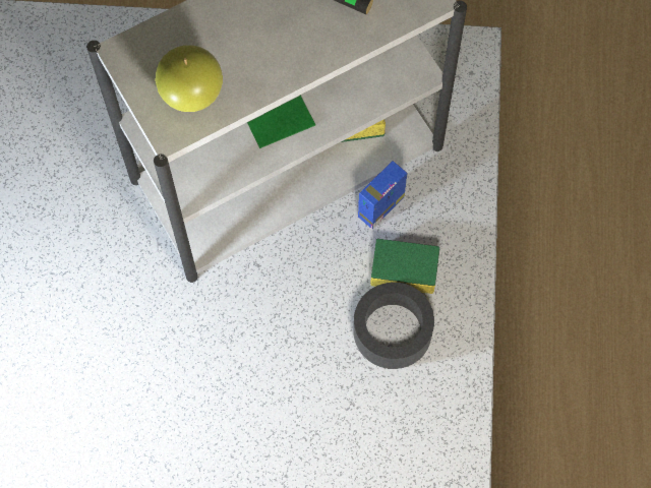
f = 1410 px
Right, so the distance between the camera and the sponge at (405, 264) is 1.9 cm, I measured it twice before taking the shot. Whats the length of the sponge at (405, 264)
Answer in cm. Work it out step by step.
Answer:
1.9 cm can't be right, so I'll go by the picture.
Depth ≈ 191.7 cm
Opposite edges: (374, 262), (436, 270)
Apparent span = sqrt((436 - 374)^2 + (270 - 262)^2) = 63 px
Real span = depth * apparent span / focal length = 191.7 * 63 / 1410 = 8.6 cm
